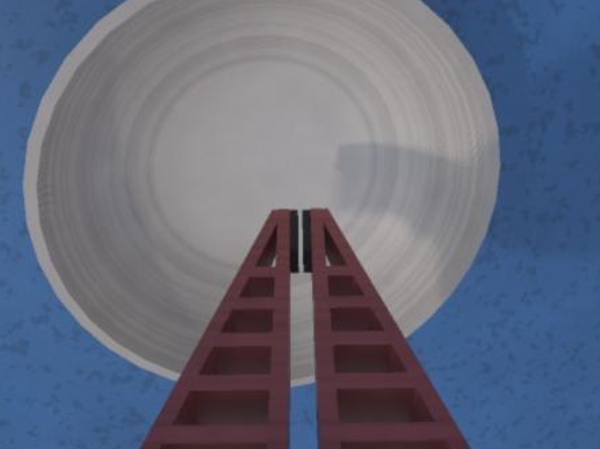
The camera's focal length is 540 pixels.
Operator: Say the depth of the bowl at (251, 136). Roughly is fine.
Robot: 0.16m.
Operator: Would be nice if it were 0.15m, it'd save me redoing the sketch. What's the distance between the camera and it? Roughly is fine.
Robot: 0.16m.
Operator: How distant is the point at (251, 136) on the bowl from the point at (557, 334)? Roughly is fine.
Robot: 0.16m.
